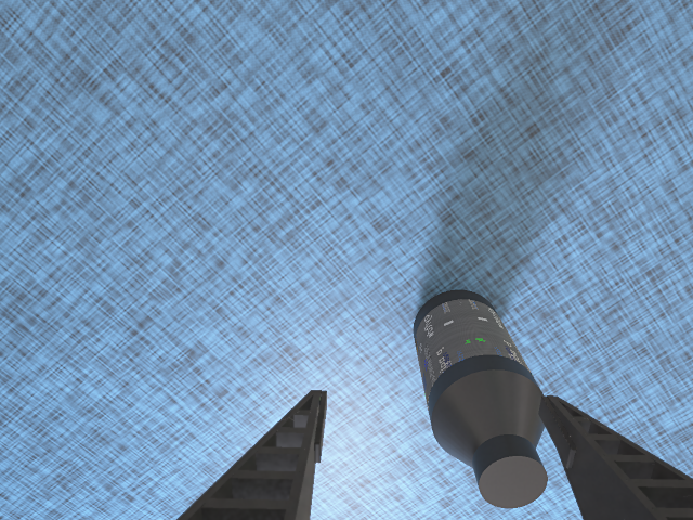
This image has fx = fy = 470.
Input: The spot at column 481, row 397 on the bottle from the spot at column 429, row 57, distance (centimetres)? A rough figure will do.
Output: about 19 cm
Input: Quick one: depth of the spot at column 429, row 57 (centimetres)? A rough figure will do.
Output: about 26 cm
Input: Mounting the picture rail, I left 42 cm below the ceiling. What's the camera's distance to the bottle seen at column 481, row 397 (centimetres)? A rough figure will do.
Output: about 22 cm
